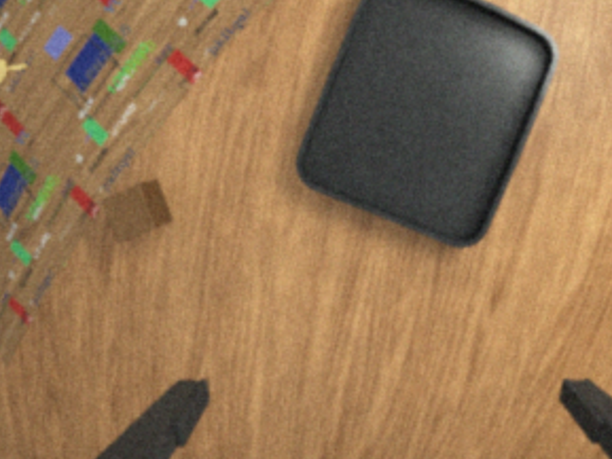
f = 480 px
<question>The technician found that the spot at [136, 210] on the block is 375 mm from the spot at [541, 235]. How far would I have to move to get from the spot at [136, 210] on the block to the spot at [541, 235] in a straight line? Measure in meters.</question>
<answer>0.375 metres</answer>
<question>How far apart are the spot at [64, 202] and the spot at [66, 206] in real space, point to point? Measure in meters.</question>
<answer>0.005 metres</answer>
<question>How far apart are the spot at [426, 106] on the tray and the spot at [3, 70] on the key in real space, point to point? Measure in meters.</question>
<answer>0.453 metres</answer>
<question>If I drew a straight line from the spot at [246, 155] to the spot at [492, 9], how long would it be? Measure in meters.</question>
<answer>0.256 metres</answer>
